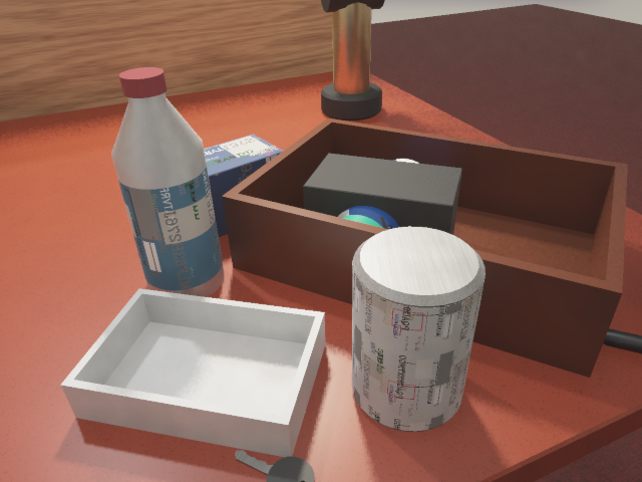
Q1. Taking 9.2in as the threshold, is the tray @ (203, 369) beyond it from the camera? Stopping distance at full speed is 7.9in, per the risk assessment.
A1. yes

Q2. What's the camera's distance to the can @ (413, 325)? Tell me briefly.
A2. The can @ (413, 325) sits about 10.6in away.

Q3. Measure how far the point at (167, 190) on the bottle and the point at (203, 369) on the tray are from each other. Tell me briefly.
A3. Just about 5.2in.

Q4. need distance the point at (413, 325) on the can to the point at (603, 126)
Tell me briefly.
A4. That's roughly 114.5in.

